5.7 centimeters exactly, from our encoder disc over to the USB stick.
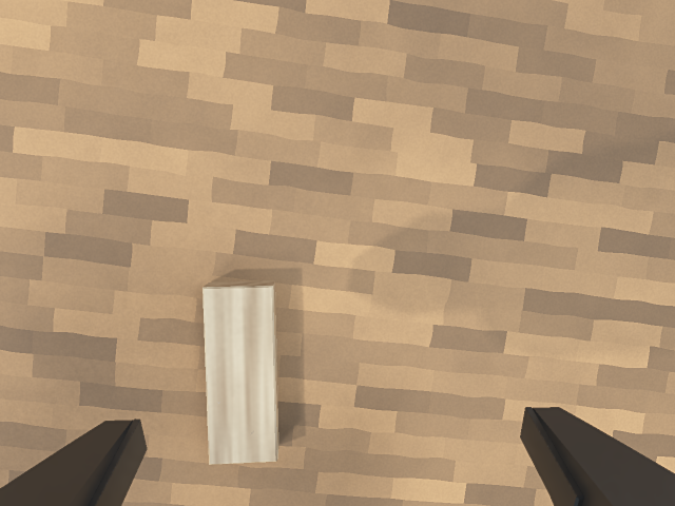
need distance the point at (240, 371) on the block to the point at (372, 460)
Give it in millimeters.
59 mm
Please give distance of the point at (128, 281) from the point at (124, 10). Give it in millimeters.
87 mm
